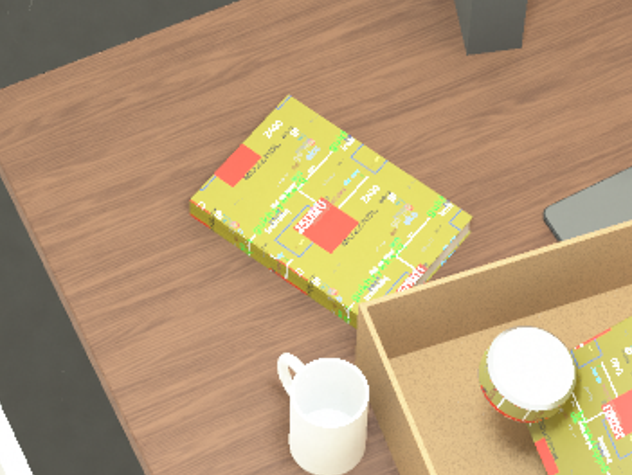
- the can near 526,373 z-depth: 3.25 metres
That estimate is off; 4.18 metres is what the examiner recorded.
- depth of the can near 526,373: 4.18 metres
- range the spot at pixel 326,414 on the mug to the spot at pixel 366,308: 0.17 metres
